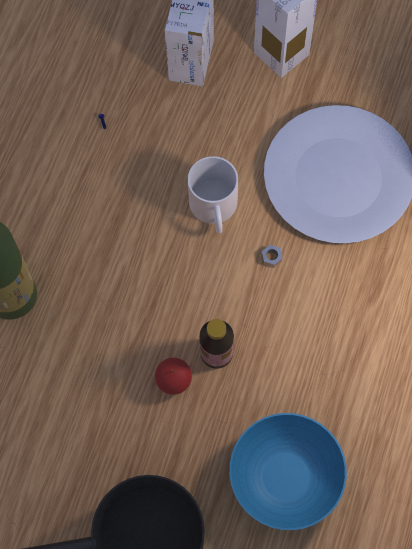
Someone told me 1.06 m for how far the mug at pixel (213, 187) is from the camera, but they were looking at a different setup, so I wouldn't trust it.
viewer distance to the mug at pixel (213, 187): 1.97 m
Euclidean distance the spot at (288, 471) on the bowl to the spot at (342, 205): 0.47 m
